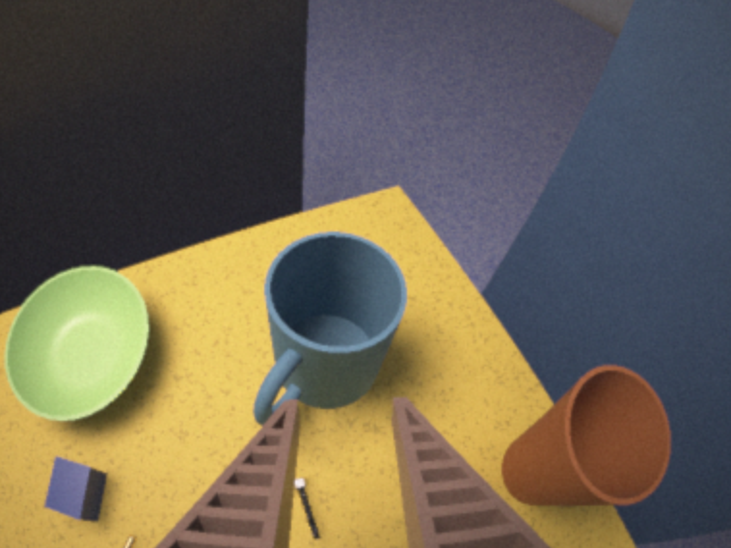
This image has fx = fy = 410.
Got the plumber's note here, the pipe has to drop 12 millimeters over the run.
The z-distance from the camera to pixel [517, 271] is 734 millimeters.
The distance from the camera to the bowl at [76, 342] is 262 millimeters.
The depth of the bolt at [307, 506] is 226 millimeters.
